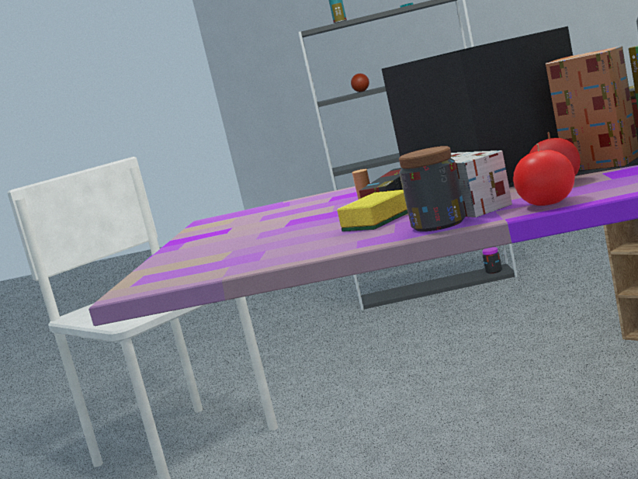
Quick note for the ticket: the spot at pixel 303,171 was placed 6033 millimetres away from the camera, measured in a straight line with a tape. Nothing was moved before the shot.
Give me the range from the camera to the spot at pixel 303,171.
6033 millimetres.
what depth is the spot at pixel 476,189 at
Approximately 1137 millimetres.
